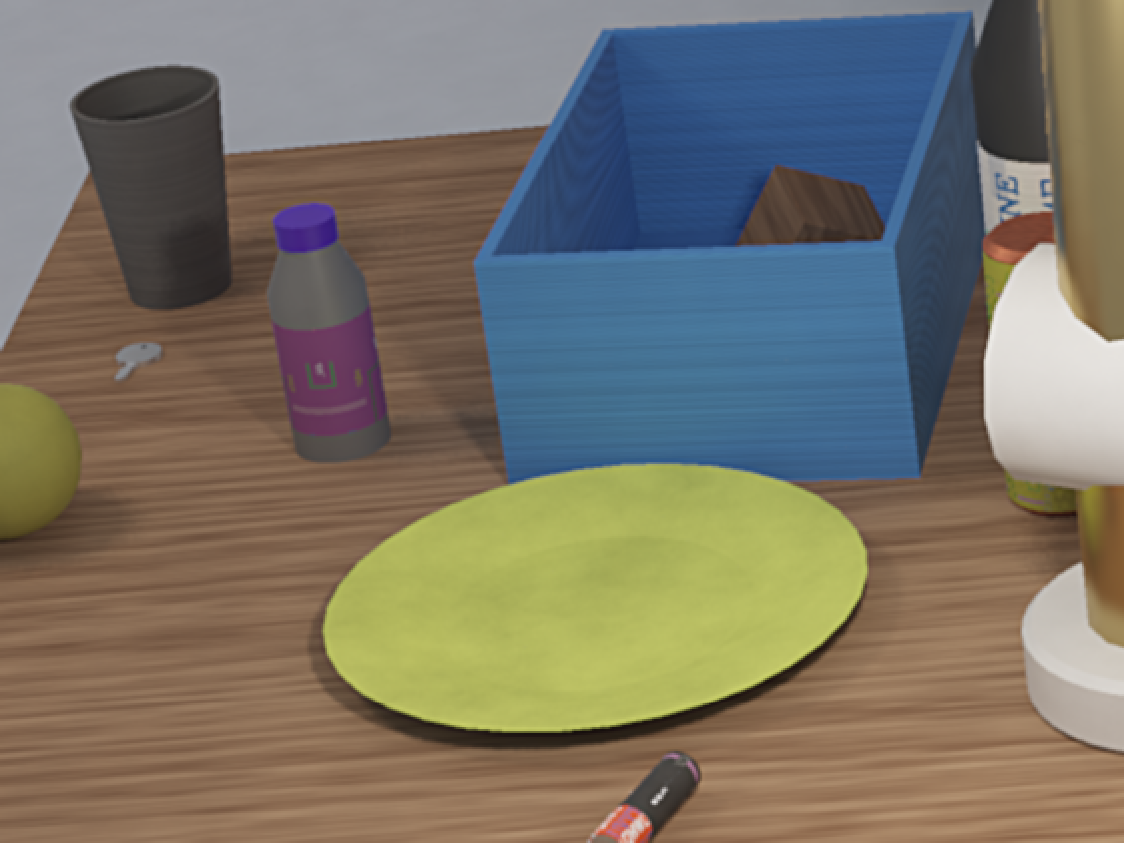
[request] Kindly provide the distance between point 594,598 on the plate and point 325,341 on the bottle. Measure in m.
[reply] ~0.23 metres
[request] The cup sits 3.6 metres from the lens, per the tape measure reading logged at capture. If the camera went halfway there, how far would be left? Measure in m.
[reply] 1.8 metres
